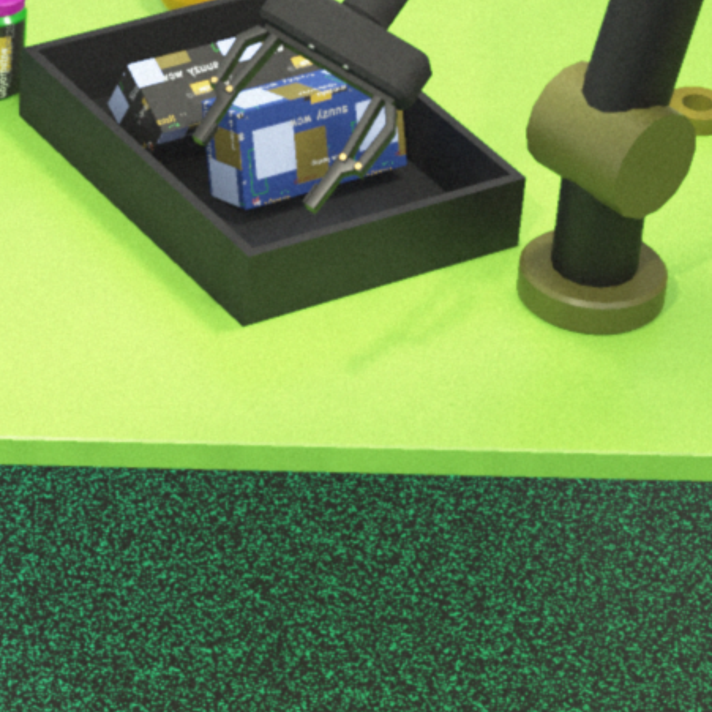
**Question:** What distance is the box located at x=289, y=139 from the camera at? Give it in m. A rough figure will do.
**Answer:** Approx. 4 metres.

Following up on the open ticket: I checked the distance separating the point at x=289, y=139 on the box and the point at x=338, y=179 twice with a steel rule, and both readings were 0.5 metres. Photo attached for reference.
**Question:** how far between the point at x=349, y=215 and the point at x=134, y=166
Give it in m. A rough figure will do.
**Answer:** Approx. 0.2 metres.

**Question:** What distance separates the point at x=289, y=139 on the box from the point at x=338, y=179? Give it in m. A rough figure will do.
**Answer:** 0.5 metres.

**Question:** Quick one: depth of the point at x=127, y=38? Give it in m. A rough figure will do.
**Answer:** Approx. 4.3 metres.

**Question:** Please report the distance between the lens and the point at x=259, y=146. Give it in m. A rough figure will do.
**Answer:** Approx. 4.2 metres.

